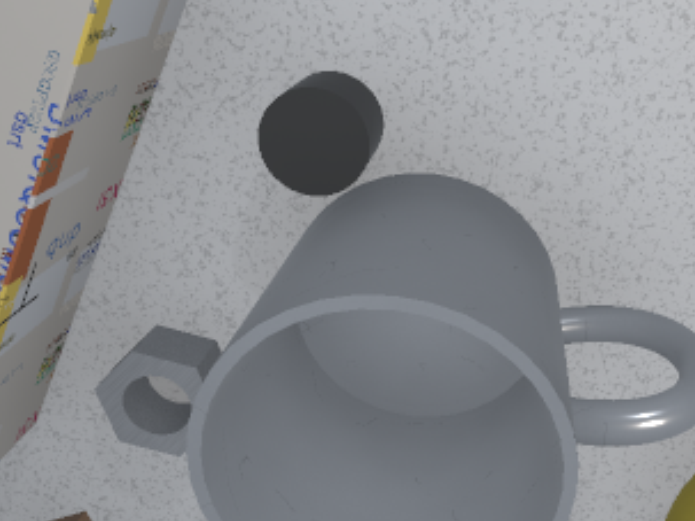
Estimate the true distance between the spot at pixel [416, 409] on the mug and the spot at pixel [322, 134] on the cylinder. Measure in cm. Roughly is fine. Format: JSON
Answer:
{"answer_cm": 10}
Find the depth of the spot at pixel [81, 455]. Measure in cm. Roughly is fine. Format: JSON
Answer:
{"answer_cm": 29}
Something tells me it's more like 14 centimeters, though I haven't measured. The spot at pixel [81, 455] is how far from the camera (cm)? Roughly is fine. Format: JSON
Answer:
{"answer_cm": 29}
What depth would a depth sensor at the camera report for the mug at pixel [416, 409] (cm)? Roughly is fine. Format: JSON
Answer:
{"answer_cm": 25}
